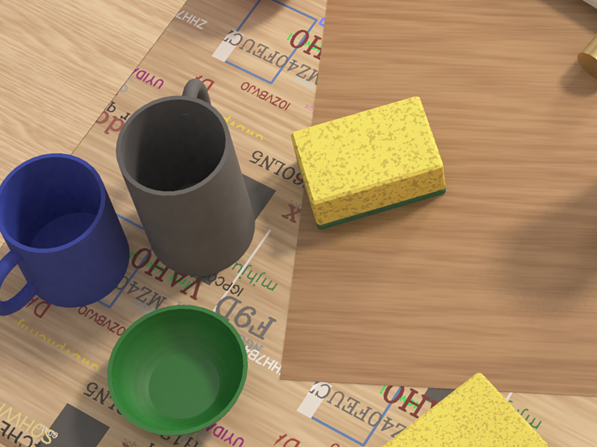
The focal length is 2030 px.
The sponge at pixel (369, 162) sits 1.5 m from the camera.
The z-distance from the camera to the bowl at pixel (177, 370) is 1.5 m.
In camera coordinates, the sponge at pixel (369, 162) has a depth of 1.5 m.
